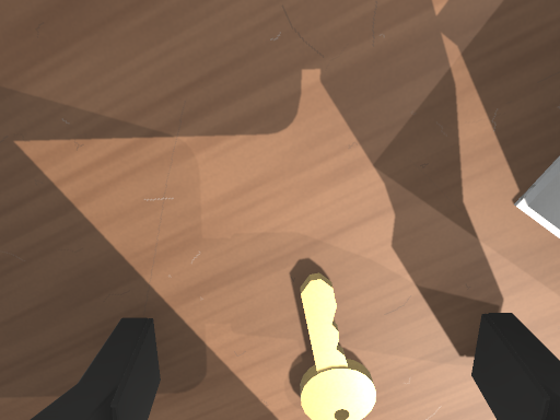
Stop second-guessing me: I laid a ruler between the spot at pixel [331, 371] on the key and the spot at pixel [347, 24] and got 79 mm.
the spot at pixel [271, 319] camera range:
113 mm.
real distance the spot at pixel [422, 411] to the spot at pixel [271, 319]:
51 mm.
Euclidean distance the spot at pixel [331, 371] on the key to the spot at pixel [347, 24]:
79 mm.
